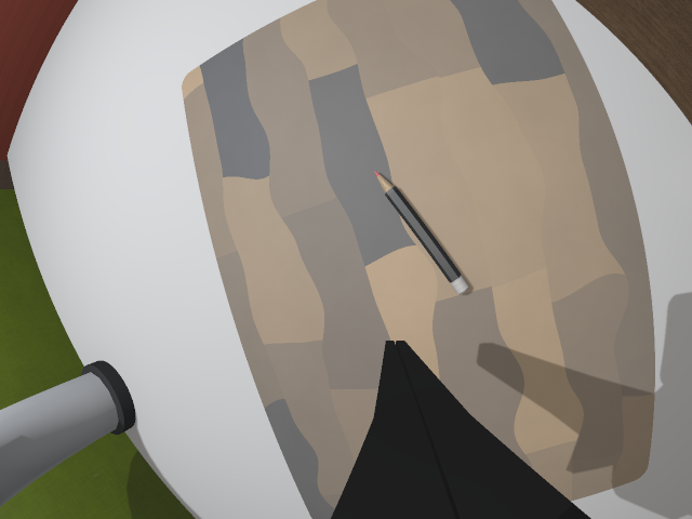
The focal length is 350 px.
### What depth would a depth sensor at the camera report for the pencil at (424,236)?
about 19.8 cm

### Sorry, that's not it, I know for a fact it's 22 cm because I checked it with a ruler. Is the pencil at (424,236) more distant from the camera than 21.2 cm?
yes

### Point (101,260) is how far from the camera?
about 34.4 cm

